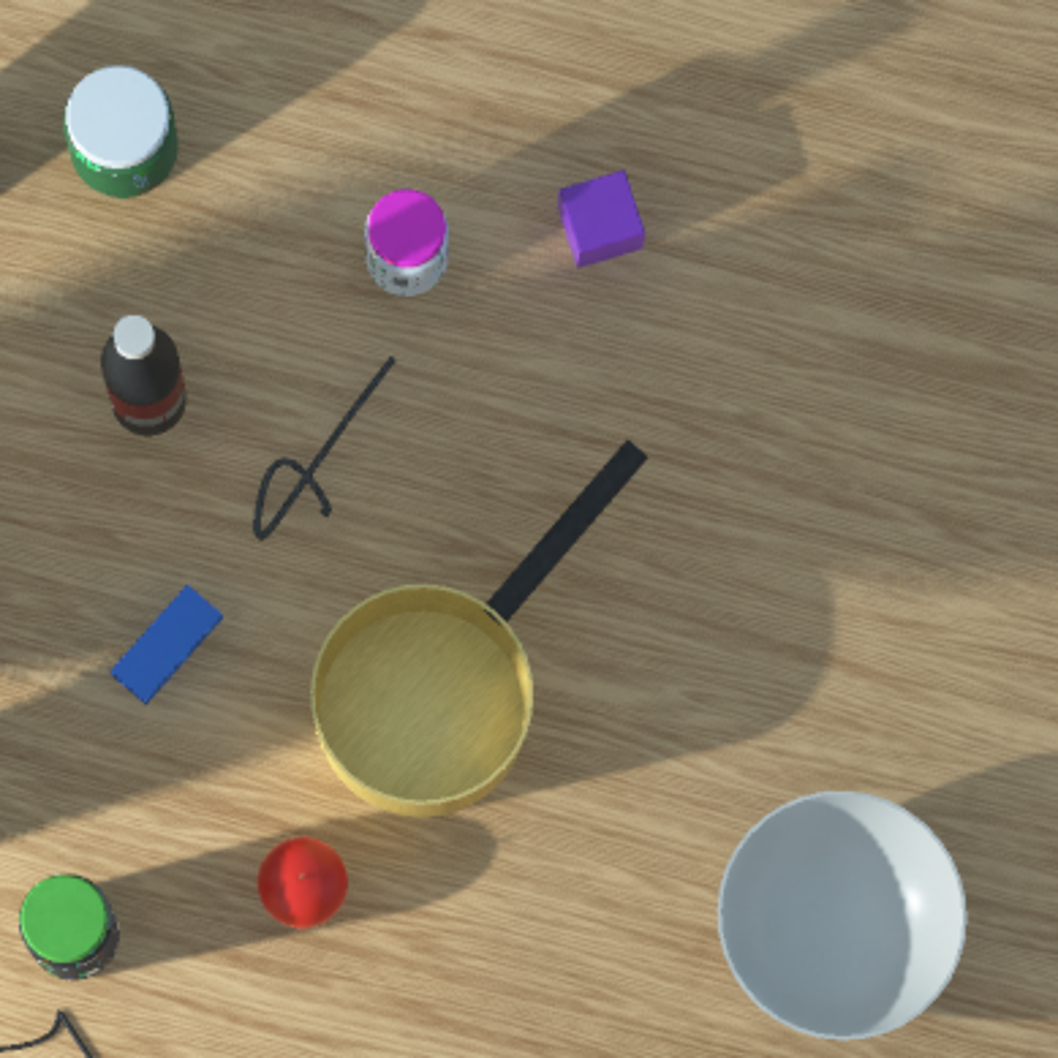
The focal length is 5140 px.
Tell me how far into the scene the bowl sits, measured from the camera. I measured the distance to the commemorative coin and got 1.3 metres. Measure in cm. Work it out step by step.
Physical size ≈ 18.7 cm
Opposite edges: (719, 915), (964, 915)
Size in pixels = 964 - 719 = 245 px
Distance = focal length * physical size / size in pixels = 5140 * 18.7 / 245 = 392.3 cm
